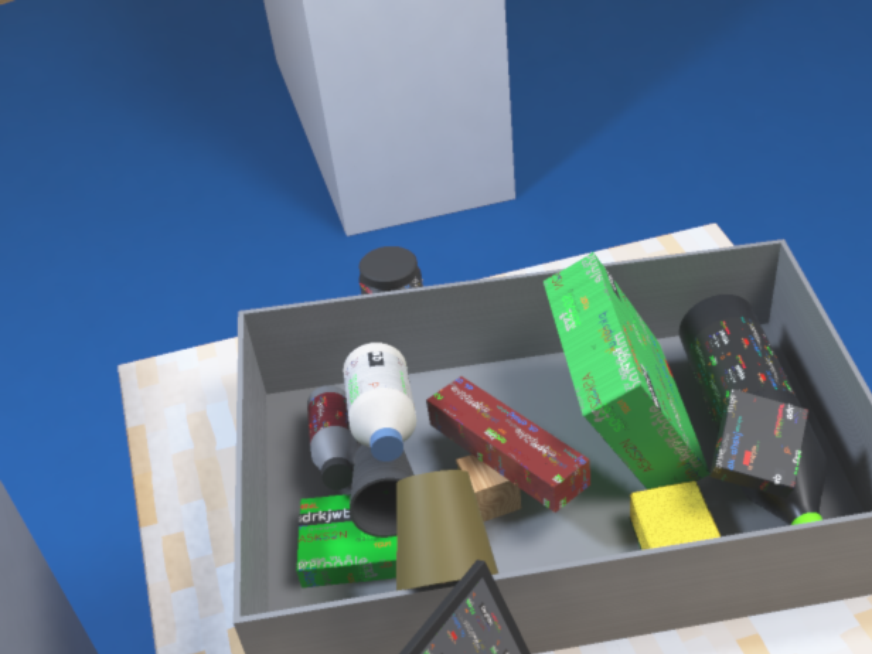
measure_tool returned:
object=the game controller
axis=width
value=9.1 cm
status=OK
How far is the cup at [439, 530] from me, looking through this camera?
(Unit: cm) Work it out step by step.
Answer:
Real size ≈ 7.0 cm
Opposite edges: (397, 534), (481, 520)
Size in the image = sqrt((481 - 397)^2 + (534 - 520)^2) = 85 px
Focal length ≈ 1110 px
Depth = focal length * real size / size in the image = 1110 * 7.0 / 85 = 91.4 cm
